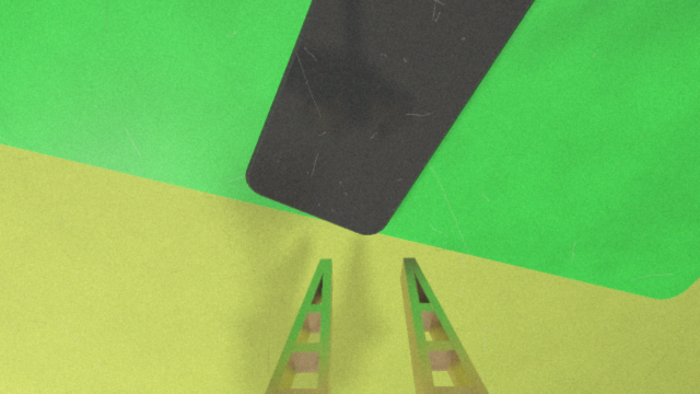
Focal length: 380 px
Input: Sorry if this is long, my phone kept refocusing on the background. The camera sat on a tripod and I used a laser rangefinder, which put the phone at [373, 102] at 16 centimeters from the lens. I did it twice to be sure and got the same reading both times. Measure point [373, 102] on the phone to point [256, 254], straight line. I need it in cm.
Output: 11 centimeters
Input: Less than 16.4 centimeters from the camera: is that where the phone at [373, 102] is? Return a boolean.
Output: true
